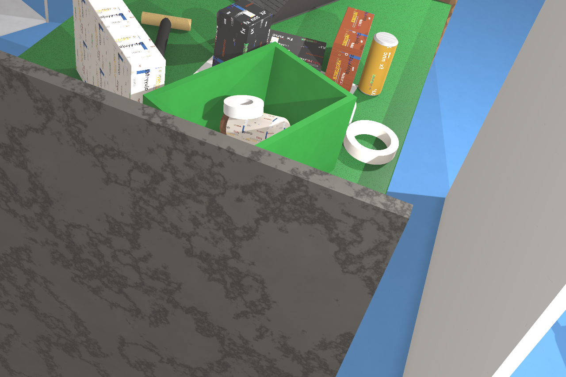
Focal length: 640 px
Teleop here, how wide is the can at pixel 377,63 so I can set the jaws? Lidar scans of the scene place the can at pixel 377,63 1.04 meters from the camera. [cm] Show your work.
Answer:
Distance = 104.0 cm (as stated)
Edge pixels: (366, 60), (389, 67)
Size in pixels = √((389 − 366)² + (67 − 60)²) = 24 px
Physical size = distance × size in pixels / focal length = 104.0 × 24 / 640 = 3.9 cm
